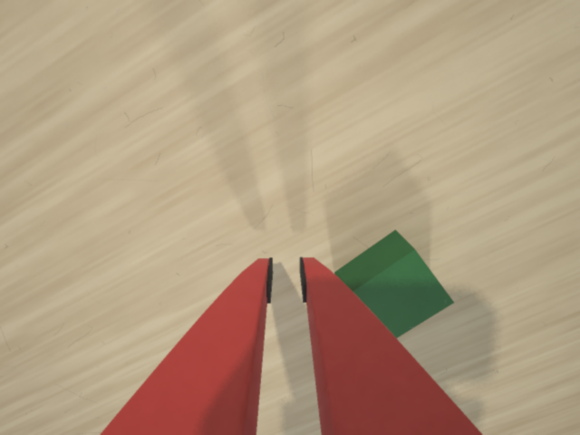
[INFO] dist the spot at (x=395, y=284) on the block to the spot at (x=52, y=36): 17.1 cm
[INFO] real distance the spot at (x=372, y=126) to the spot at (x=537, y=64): 7 cm
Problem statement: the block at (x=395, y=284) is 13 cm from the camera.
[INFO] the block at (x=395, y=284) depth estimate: 13 cm
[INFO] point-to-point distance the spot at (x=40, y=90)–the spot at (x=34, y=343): 13.6 cm
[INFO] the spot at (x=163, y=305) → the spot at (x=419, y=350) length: 14.3 cm
